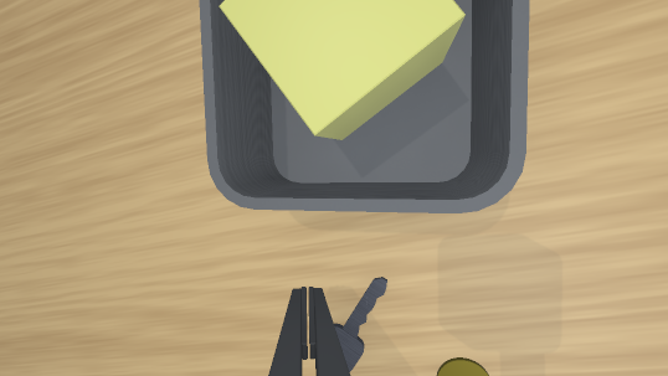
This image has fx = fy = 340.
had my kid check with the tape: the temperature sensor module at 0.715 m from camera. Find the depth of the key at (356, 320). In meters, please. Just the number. 0.159
